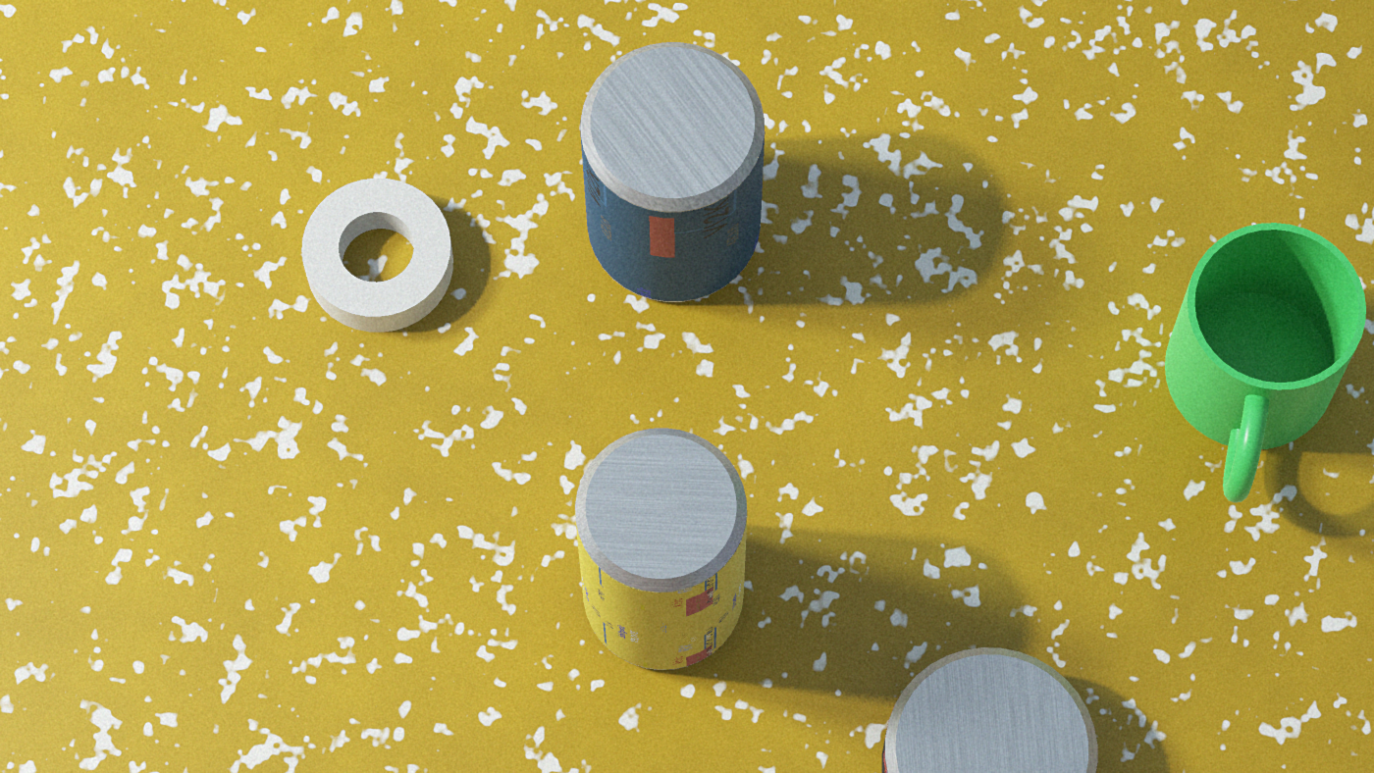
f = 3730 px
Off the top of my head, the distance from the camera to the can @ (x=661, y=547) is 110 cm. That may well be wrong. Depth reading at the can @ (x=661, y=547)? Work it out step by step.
Physical span ≈ 6.4 cm
Endpoints: (578, 548), (745, 548)
Apparent span = 745 − 578 = 167 px
Depth = focal length × physical span / apparent span = 3730 × 6.4 / 167 = 142.9 cm
